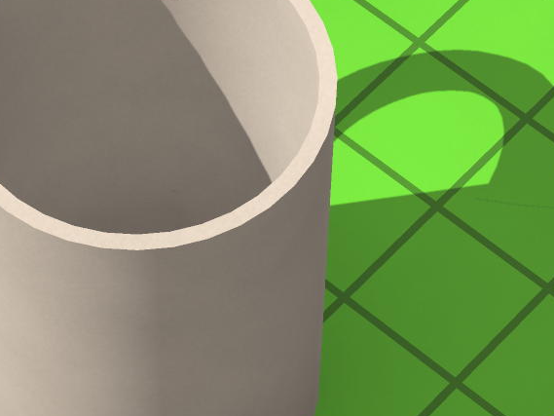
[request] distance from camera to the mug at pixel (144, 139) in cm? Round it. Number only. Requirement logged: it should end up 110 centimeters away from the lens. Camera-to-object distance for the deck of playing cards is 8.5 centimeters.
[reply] 56
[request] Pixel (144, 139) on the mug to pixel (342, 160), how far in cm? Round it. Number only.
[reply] 6
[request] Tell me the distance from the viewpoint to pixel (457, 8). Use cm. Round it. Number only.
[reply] 62
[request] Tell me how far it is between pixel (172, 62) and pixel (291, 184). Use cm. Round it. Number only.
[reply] 7
